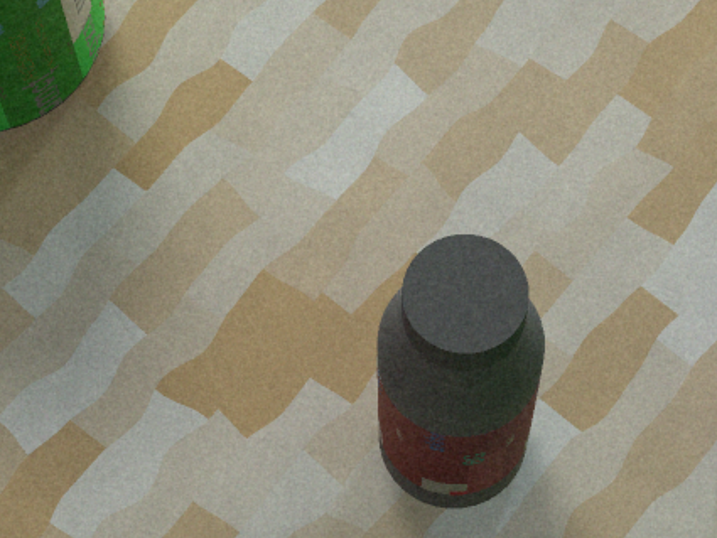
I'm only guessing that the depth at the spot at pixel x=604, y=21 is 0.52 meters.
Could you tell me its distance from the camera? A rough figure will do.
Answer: About 0.69 meters
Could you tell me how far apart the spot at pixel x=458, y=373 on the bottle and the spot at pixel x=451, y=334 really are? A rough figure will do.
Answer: About 0.02 meters
